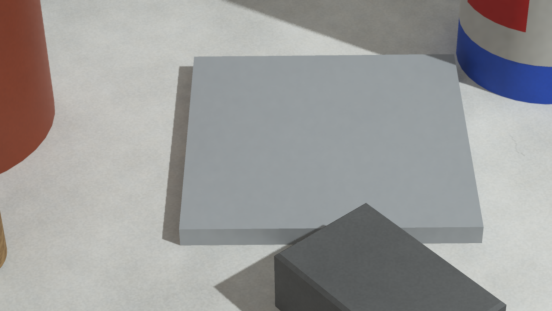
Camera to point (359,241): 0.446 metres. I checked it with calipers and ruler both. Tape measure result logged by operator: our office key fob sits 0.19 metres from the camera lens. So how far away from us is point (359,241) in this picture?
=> 0.446 metres.
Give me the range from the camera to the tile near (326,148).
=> 0.512 metres.
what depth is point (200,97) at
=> 0.538 metres.
